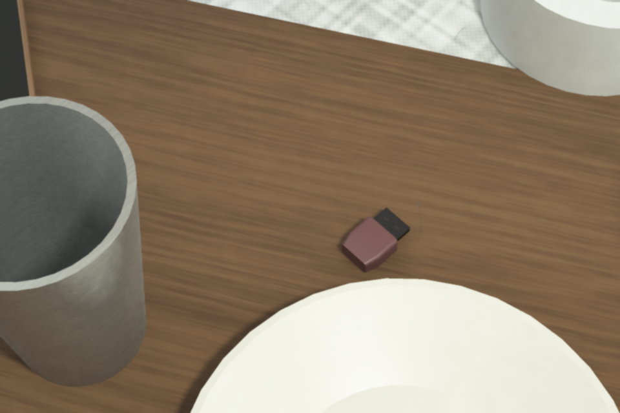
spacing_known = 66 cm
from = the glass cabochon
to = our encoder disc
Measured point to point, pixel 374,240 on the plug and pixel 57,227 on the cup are 12.8 cm apart.
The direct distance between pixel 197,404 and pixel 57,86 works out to 18.2 cm.
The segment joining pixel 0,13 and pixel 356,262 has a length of 21.1 cm.
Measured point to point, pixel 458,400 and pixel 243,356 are 8.6 cm apart.
